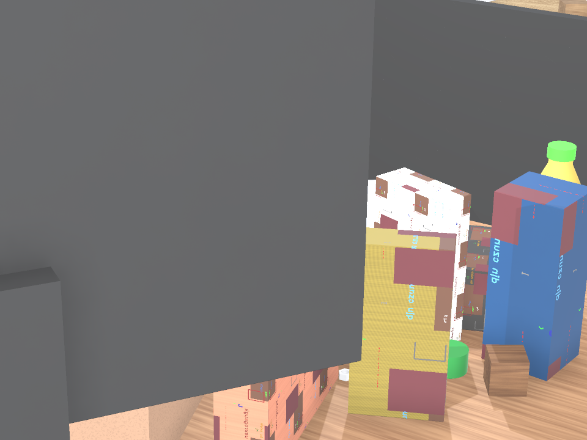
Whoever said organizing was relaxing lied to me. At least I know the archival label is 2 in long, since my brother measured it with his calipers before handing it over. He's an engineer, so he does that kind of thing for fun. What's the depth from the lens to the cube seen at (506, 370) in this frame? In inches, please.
51.6 in.

